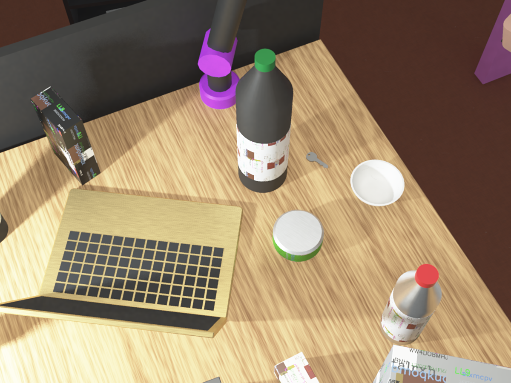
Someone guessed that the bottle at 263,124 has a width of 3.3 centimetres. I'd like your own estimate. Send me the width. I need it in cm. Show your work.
Distance ≈ 110.0 cm
Endpoints: (236, 120), (291, 120)
Size in pixels = 291 - 236 = 55 px
Focal length ≈ 710 px
Actual size = distance · size in pixels / focal length = 110.0 · 55 / 710 = 8.5 cm
